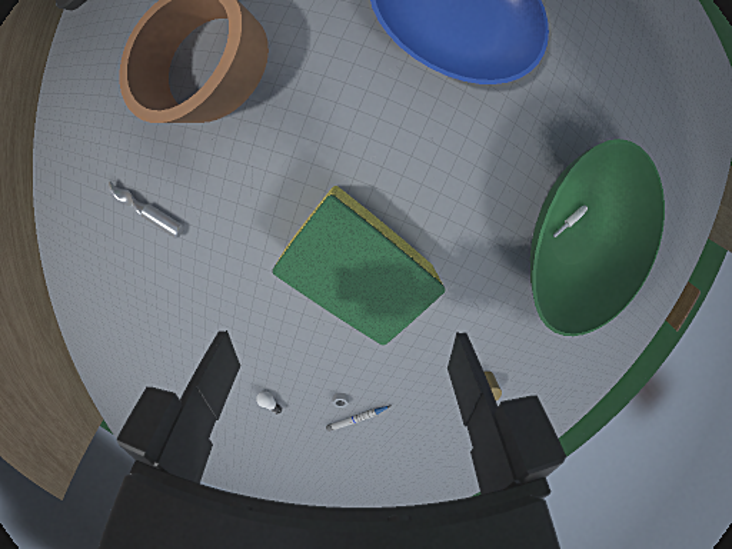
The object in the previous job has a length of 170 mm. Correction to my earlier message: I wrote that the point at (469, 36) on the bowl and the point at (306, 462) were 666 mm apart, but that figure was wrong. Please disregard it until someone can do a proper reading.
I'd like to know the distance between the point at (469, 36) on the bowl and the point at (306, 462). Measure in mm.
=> 555 mm.
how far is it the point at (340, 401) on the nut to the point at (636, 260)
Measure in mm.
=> 349 mm.
